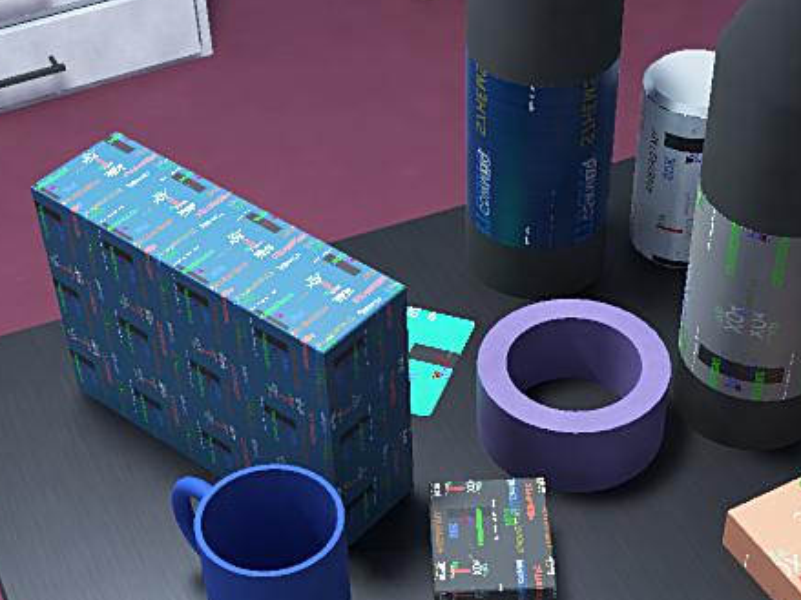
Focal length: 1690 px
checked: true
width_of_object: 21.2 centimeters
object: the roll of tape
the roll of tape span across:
21.2 centimeters.
